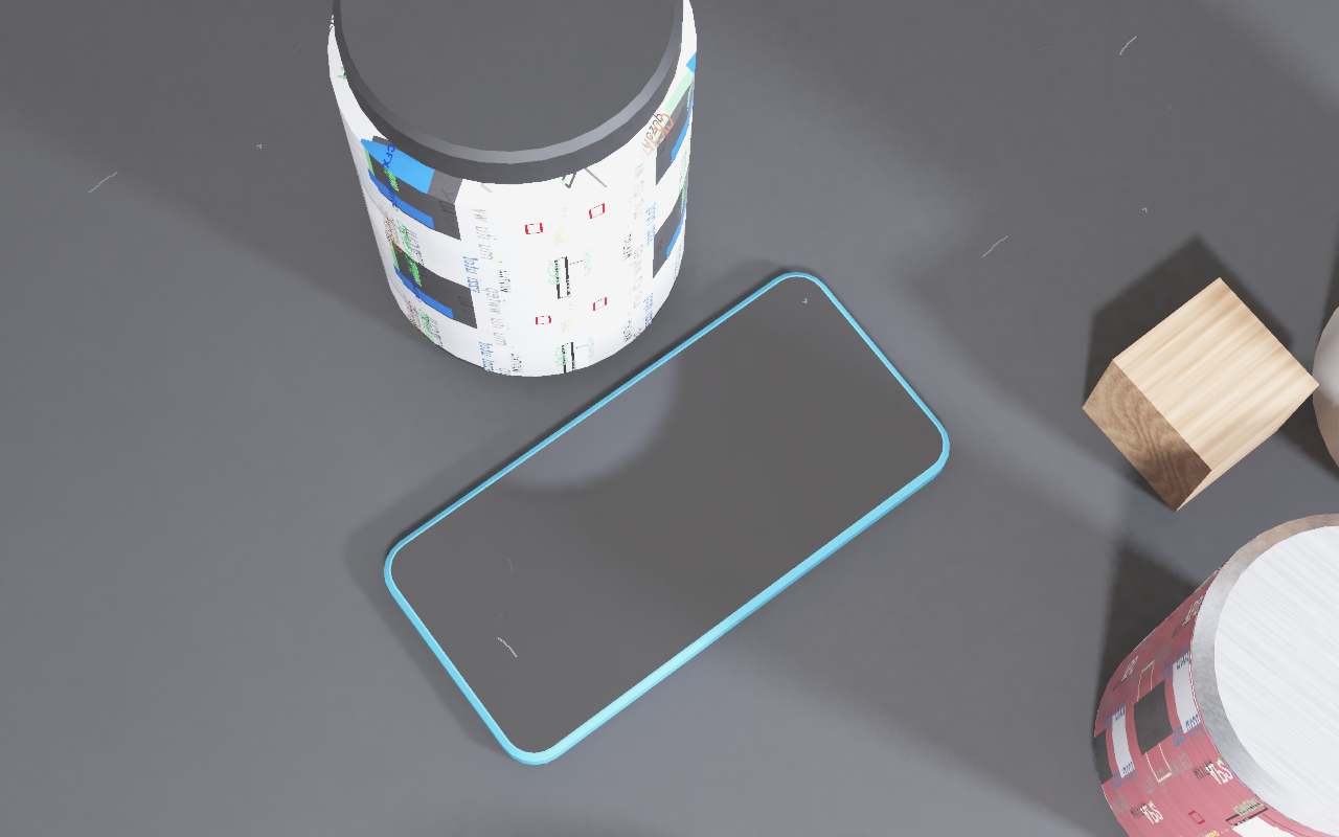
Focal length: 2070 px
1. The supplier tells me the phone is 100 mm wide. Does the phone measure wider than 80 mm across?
Yes
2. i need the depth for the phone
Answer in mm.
It's 780 mm away.
